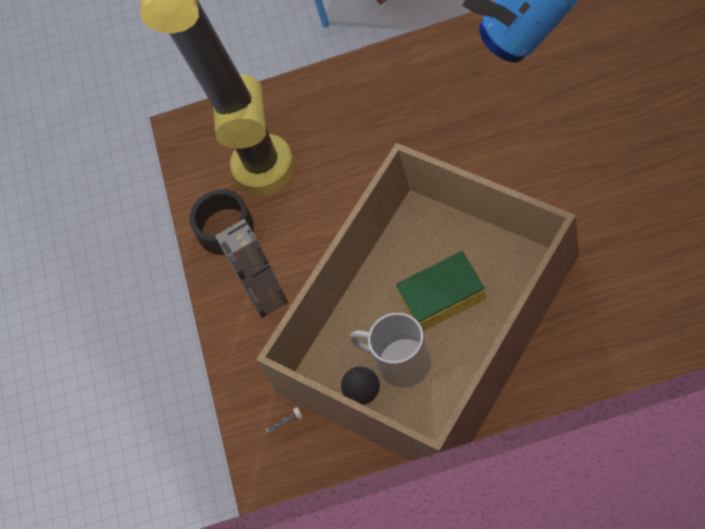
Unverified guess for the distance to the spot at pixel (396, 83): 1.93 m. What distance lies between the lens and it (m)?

2.33 m

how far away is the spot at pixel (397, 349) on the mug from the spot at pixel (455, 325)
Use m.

0.09 m

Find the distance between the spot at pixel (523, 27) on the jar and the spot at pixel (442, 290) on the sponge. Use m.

0.4 m

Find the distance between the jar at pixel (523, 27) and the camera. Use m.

1.98 m

